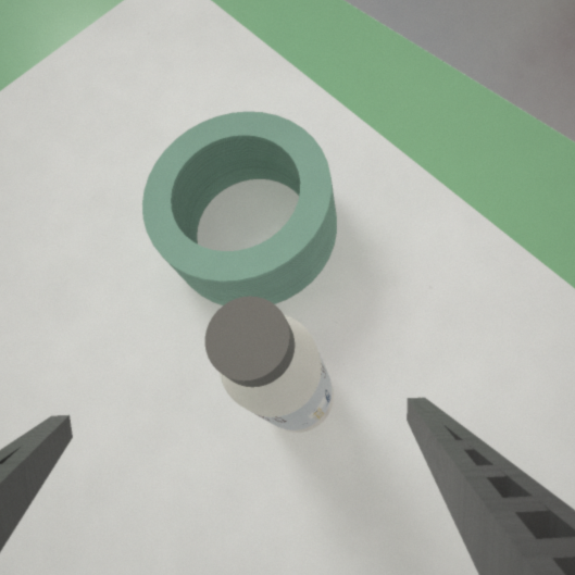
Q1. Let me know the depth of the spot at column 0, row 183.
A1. approx. 38.3 centimetres

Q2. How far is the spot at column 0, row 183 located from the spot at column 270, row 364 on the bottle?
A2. approx. 31.6 centimetres

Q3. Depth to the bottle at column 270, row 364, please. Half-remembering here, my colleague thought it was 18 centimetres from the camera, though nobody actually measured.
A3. approx. 17.1 centimetres

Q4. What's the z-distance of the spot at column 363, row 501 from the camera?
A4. approx. 26.7 centimetres

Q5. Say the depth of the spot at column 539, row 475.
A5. approx. 25.9 centimetres

